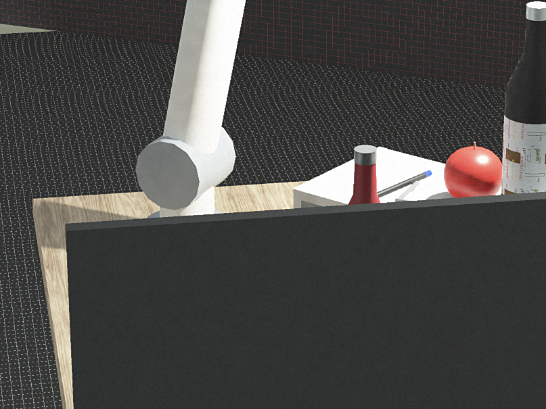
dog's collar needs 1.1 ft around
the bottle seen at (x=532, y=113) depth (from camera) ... 8.9 ft
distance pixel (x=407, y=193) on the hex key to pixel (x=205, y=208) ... 1.2 ft
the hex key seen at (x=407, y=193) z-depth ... 9.5 ft
